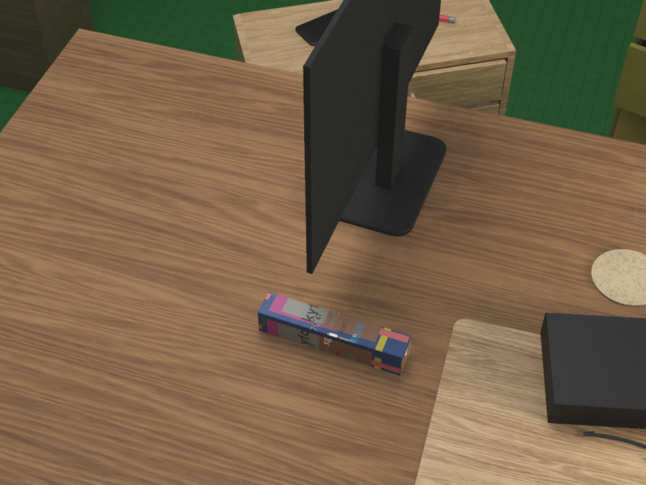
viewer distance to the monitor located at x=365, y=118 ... 1.5 m.
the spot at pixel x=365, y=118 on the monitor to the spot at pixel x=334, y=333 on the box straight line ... 0.3 m.
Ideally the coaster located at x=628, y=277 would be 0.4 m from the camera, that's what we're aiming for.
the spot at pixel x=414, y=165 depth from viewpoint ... 1.7 m.
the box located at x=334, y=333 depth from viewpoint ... 1.4 m.
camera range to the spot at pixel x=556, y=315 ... 1.4 m.
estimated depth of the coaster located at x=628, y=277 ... 1.5 m.
